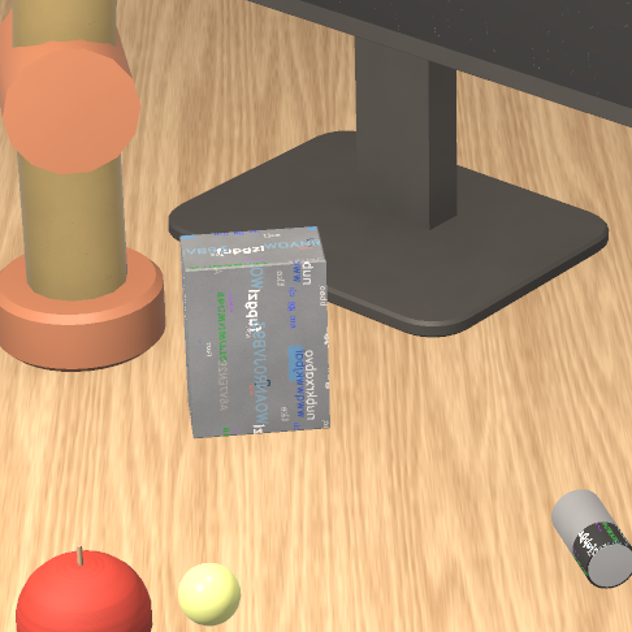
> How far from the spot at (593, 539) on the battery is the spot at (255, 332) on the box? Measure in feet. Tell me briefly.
Around 0.7 ft, point to point.
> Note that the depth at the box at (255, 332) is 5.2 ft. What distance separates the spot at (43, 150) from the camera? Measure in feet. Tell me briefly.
Depth: 5.3 ft.
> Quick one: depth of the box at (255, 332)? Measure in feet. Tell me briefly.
Based on your figure, 5.2 ft.
